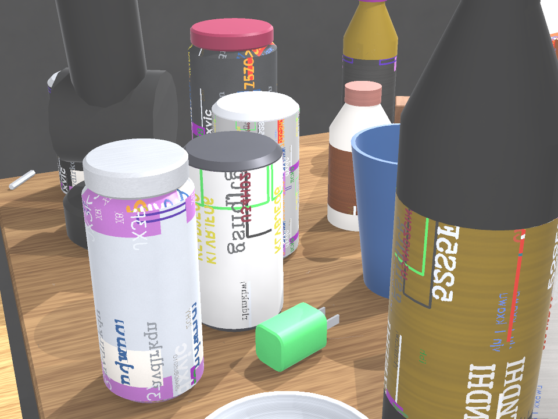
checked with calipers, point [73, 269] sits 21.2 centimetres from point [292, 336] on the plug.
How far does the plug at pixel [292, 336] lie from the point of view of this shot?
The z-distance from the camera to the plug at pixel [292, 336] is 48.1 centimetres.
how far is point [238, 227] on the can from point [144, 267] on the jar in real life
The vector from point [144, 267] on the jar to point [238, 227] on the can has a length of 9 centimetres.
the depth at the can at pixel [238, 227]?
The camera is separated from the can at pixel [238, 227] by 49.3 centimetres.
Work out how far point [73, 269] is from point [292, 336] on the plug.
Straight-line distance, point [292, 336] on the plug to point [73, 269]: 21.2 centimetres.
